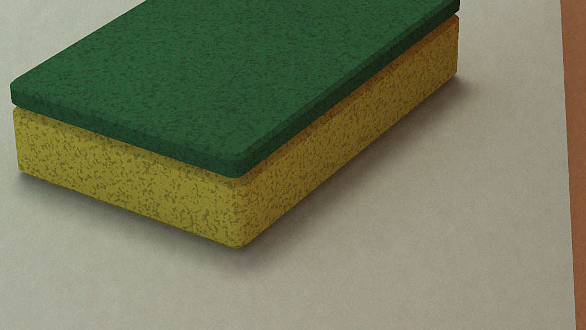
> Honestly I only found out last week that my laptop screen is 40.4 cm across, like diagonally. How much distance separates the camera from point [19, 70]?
about 47.6 cm
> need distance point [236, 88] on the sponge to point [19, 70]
about 8.8 cm
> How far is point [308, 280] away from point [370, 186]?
about 4.2 cm
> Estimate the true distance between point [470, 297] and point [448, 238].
about 2.4 cm
